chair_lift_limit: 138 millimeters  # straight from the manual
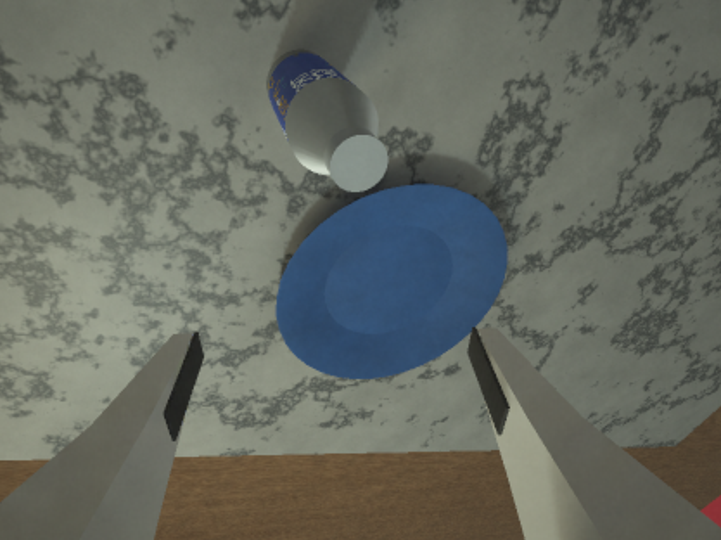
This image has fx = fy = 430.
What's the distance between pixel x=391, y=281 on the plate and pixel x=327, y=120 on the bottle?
The segment joining pixel x=391, y=281 on the plate and pixel x=327, y=120 on the bottle has a length of 280 millimeters.
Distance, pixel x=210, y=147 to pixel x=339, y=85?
The 3D distance between pixel x=210, y=147 and pixel x=339, y=85 comes to 156 millimeters.
